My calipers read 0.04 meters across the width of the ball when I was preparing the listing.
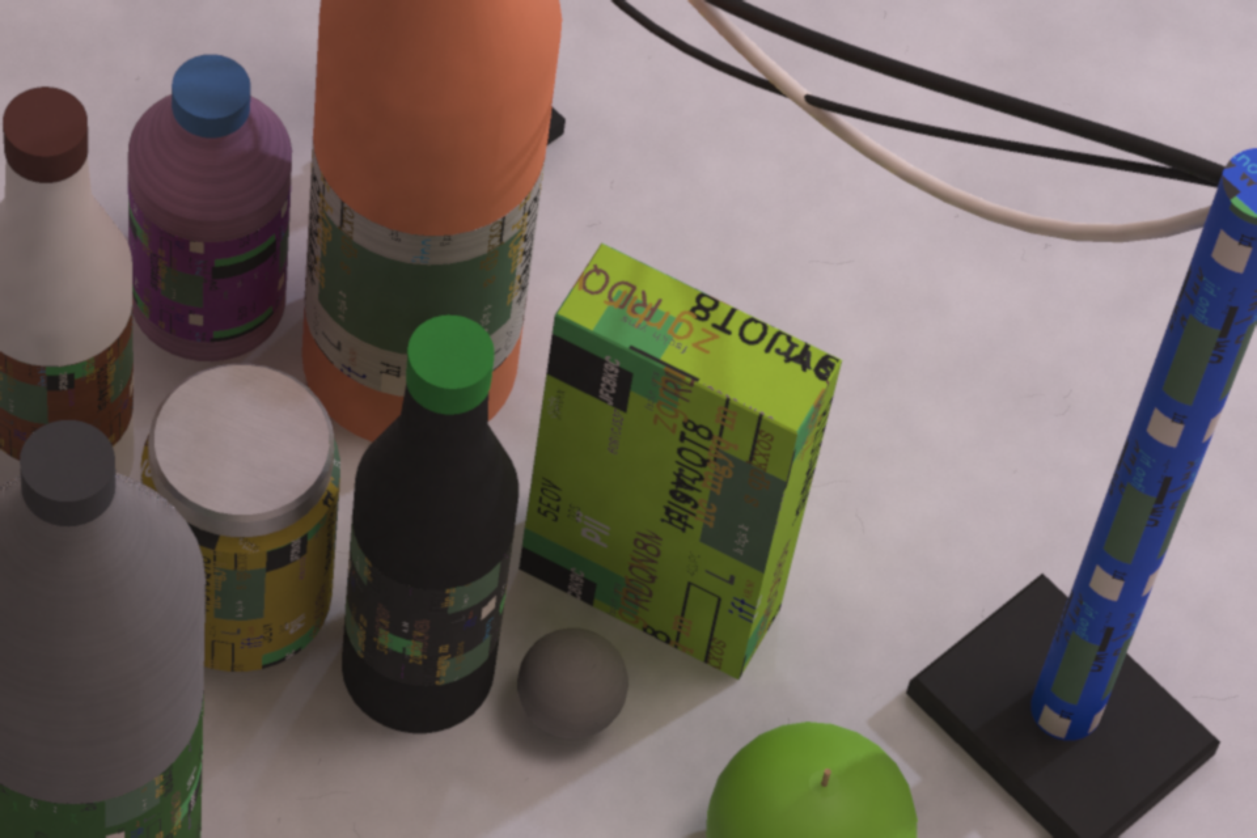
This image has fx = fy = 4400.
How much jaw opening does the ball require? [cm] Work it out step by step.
Real size = 4.0 cm (given)
No estimate is needed, so the answer is 4.0 cm.
